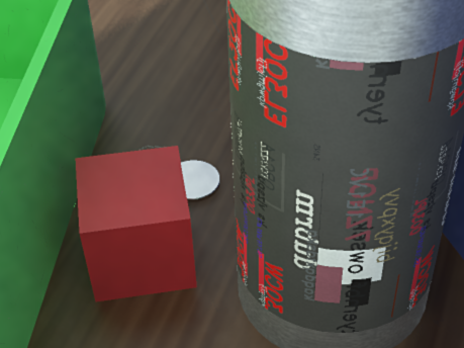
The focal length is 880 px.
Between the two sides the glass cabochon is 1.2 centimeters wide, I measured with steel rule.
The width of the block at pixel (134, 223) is 3.2 centimeters.
